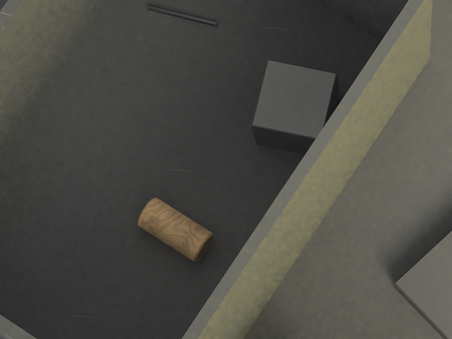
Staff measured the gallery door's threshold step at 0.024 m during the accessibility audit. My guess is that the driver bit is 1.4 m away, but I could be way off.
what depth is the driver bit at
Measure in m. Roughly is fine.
1.6 m
